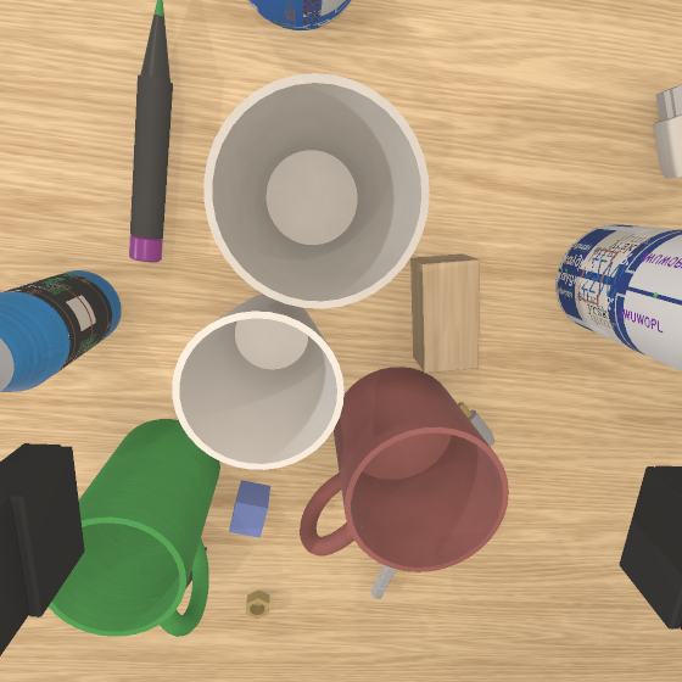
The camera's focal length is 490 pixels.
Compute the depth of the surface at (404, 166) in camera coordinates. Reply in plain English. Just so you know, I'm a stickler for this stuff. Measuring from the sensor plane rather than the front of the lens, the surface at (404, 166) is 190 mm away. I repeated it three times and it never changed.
The depth is 190 mm.
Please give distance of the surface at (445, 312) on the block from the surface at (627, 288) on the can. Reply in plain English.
I get 89 mm.
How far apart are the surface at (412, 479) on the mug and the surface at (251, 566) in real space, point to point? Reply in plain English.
It comes to 131 mm.
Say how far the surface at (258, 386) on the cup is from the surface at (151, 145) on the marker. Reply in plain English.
138 mm
